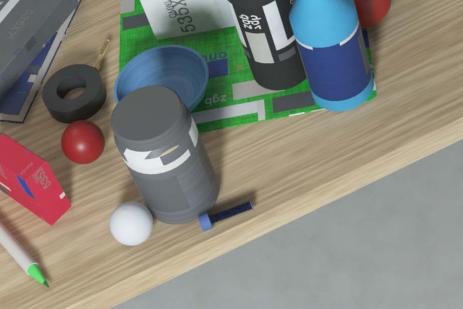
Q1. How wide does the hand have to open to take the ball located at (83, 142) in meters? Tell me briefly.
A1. The width of the ball located at (83, 142) is 0.04 m.

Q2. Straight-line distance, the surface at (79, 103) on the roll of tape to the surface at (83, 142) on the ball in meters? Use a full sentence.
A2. A straight line from the surface at (79, 103) on the roll of tape to the surface at (83, 142) on the ball would be 0.07 m long.

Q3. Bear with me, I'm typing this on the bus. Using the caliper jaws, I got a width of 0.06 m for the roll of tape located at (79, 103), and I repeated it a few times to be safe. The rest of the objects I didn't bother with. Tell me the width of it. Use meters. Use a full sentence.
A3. The width across the roll of tape located at (79, 103) works out to 0.06 m.

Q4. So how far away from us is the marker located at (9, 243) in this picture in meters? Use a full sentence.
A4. The distance between the lens and the marker located at (9, 243) is 1.17 m.

